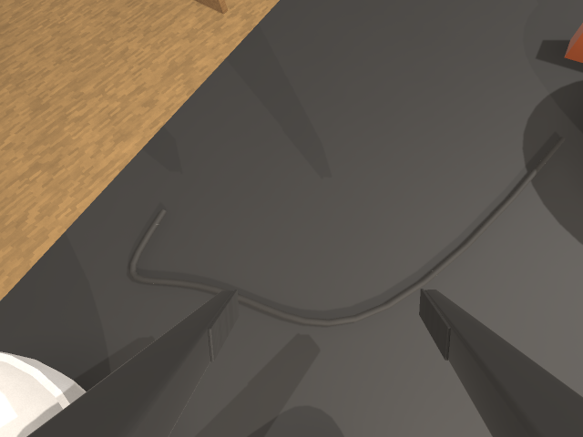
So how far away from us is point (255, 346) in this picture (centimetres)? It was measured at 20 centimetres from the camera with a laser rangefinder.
Depth: 20 centimetres.
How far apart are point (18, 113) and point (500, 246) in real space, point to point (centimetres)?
I get 165 centimetres.
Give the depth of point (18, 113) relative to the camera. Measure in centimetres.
That's 130 centimetres.
